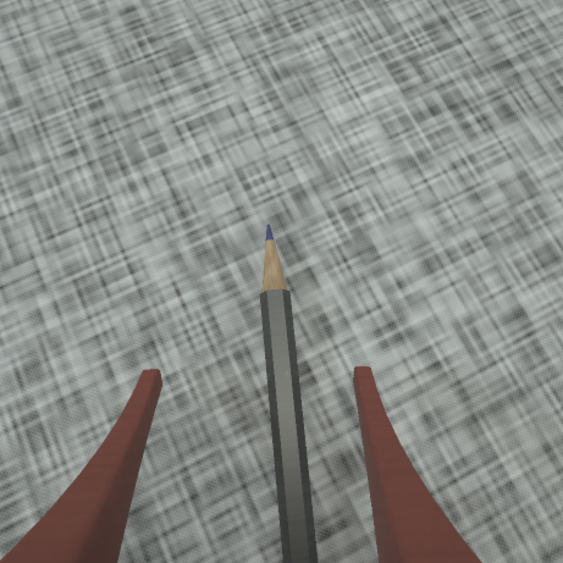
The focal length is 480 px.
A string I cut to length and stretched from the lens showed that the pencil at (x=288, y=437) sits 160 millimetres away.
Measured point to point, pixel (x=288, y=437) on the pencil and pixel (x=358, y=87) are 146 millimetres apart.
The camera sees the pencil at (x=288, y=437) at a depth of 160 millimetres.
